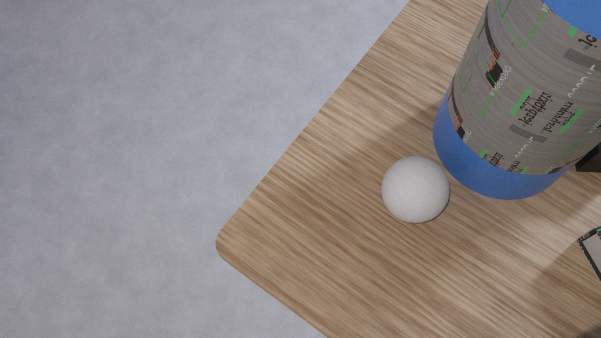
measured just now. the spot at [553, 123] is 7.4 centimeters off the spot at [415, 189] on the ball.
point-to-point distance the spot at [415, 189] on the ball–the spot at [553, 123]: 7.4 centimeters
